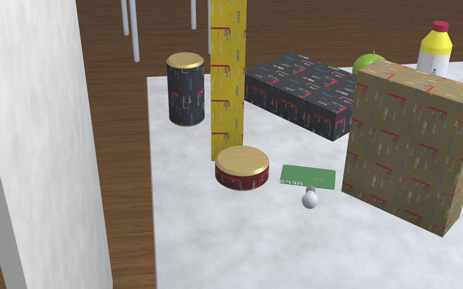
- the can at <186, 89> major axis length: 13.3 cm
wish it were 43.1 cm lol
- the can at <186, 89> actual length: 13.3 cm
